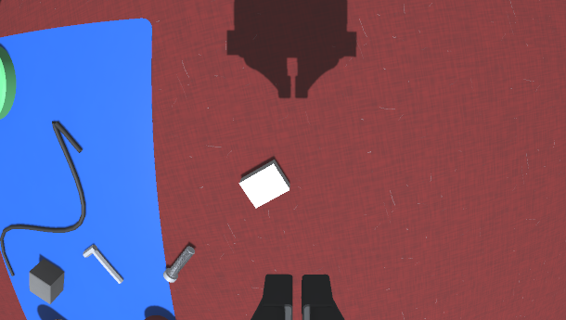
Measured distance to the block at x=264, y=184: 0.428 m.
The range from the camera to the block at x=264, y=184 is 0.428 m.
